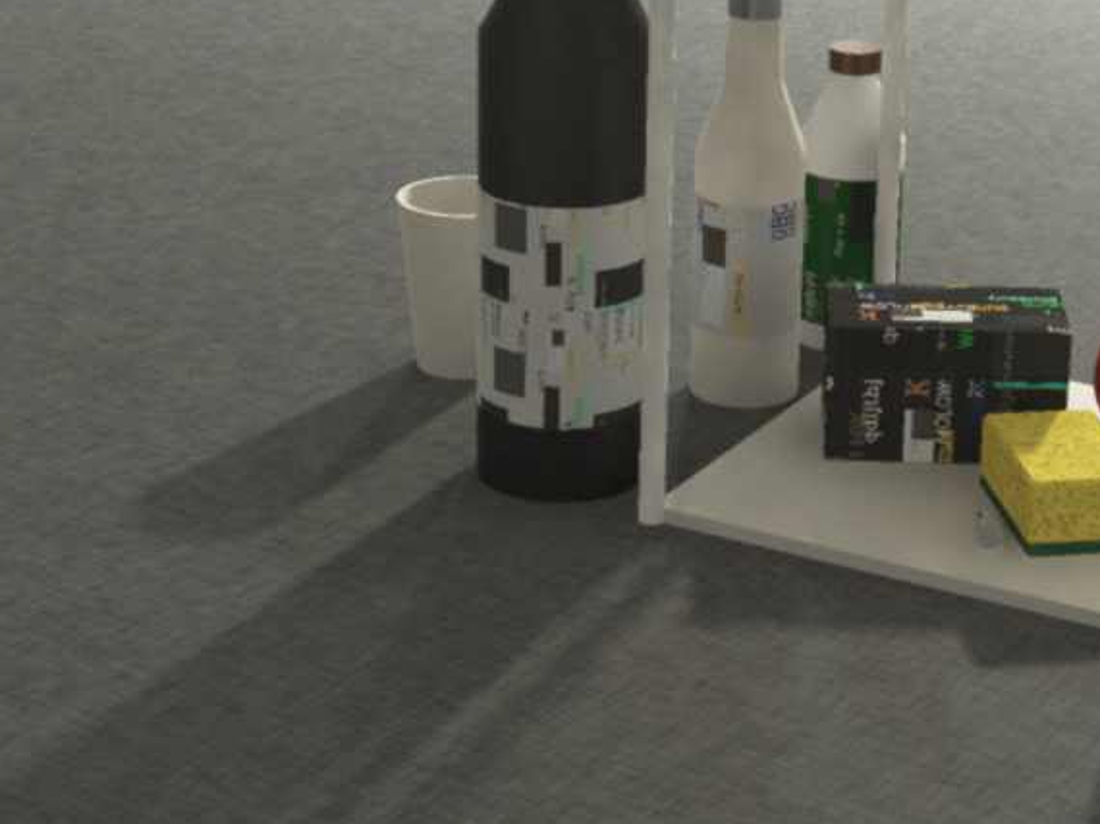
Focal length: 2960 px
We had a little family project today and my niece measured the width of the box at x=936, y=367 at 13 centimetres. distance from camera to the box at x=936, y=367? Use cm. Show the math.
Physical size: about 13.0 cm (as stated)
Opposite edges: (822, 371), (1067, 377)
Apparent size = sqrt((1067 - 822)^2 + (377 - 371)^2) = 245 px
Depth = focal length * physical size / apparent size = 2960 * 13.0 / 245 = 157.1 cm
